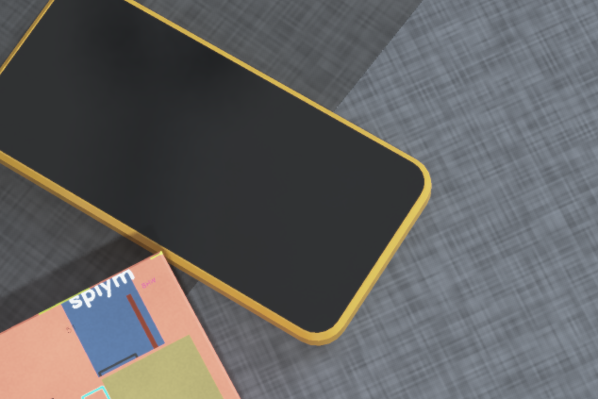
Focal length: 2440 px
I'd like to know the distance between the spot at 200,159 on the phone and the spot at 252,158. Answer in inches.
0.6 in.
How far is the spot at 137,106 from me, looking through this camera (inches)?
30.8 in.
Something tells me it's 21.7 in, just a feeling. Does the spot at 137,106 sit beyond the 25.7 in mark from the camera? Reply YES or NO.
YES.
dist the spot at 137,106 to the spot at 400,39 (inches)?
3.5 in.
